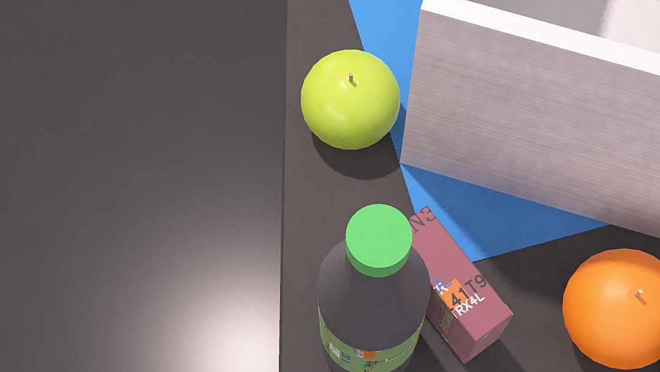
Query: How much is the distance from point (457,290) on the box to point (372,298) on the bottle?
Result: 12.3 cm
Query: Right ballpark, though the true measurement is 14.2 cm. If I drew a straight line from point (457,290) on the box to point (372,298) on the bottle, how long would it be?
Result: 14.2 cm
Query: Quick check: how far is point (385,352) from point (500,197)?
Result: 21.1 cm
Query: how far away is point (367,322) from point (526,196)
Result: 25.2 cm
